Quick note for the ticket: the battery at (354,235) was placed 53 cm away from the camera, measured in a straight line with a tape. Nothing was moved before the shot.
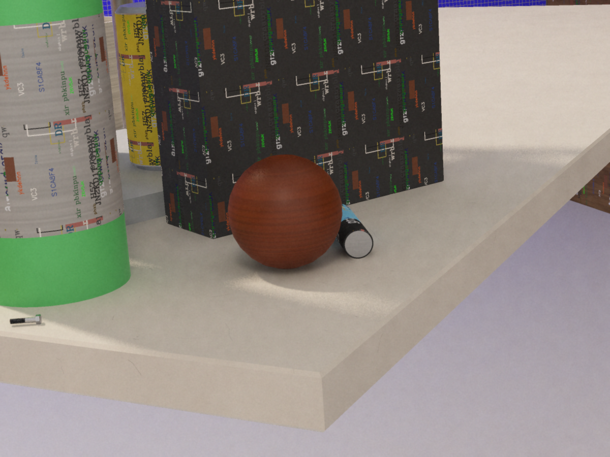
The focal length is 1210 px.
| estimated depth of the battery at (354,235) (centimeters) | 53 |
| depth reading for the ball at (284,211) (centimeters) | 50 |
